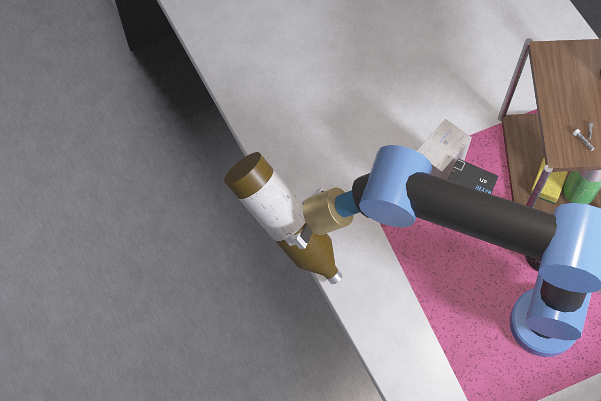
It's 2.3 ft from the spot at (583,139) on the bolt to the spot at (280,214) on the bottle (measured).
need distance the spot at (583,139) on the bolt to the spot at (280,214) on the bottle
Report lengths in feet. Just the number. 2.3
